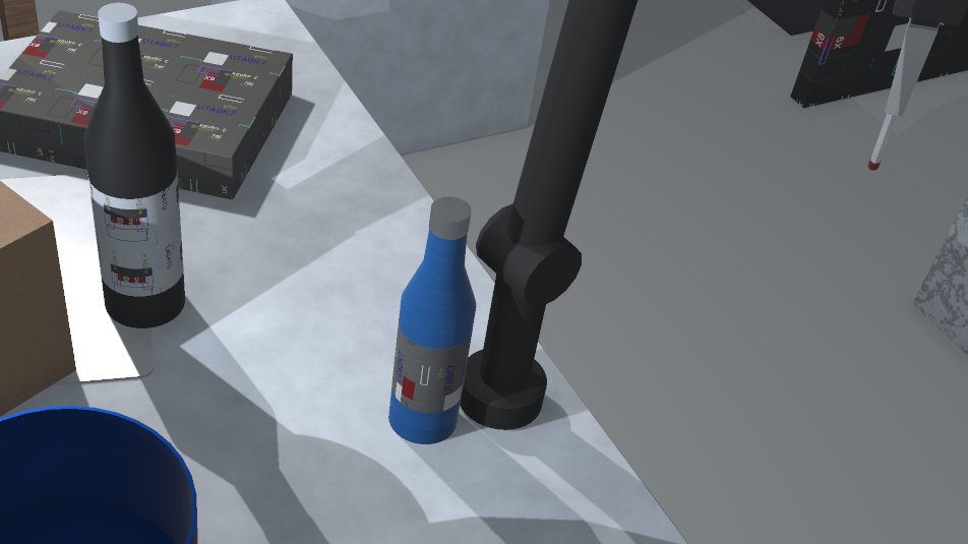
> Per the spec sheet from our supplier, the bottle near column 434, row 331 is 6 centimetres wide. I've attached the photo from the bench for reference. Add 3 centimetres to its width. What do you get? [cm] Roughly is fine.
9 centimetres.
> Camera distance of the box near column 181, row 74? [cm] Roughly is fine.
Roughly 139 centimetres.
